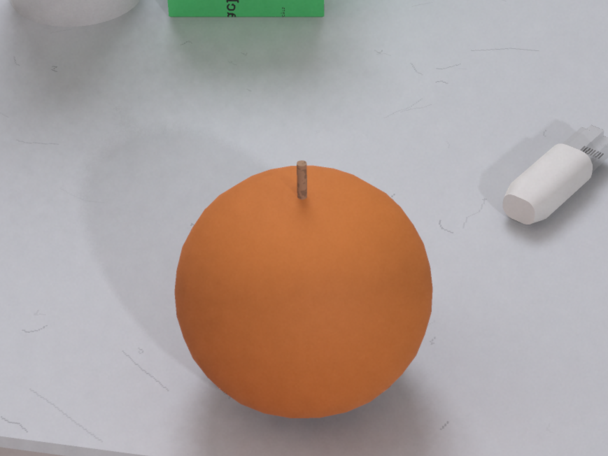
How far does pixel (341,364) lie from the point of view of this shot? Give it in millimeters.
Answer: roughly 363 millimeters
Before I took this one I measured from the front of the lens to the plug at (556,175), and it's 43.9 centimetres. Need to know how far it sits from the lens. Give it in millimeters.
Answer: 439 millimeters
